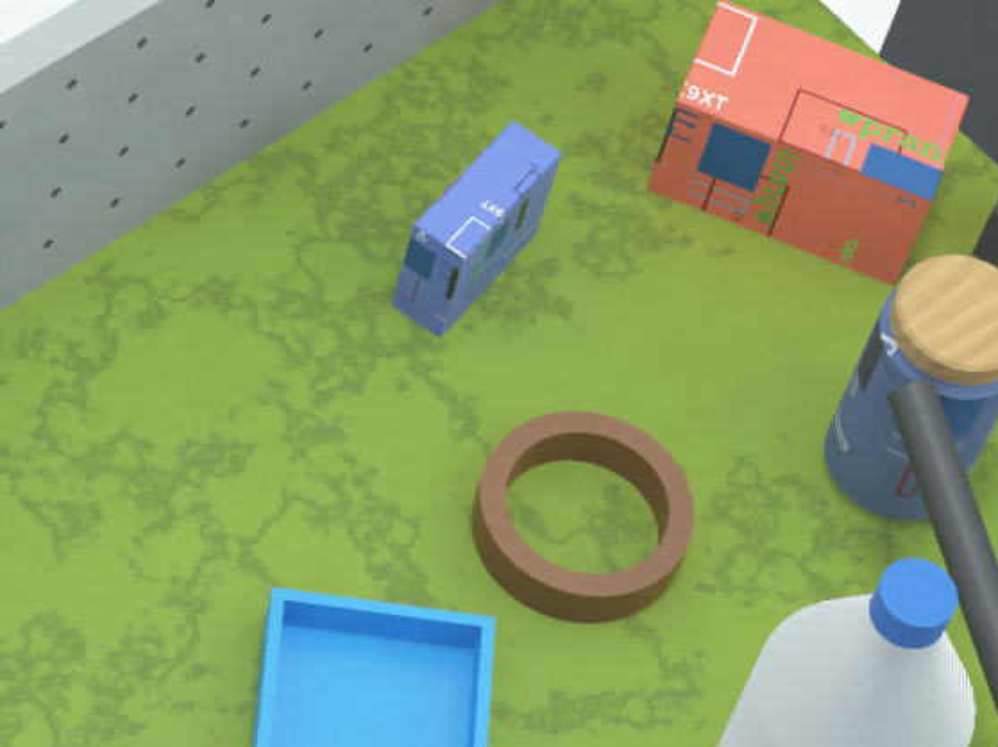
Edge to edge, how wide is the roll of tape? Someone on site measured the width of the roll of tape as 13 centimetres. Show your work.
Physical size = 13.0 cm (your figure)
Answer: 13.0 cm
